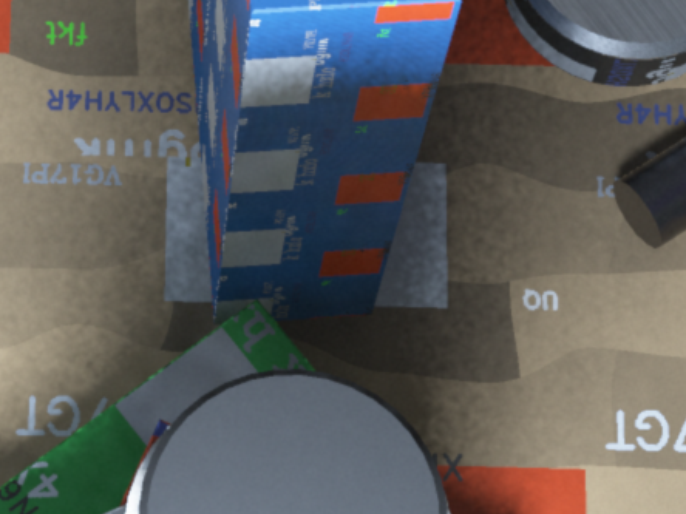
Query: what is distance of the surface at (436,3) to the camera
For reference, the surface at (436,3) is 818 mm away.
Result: 818 mm.
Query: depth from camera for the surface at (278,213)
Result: 972 mm.
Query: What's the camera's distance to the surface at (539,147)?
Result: 1112 mm.
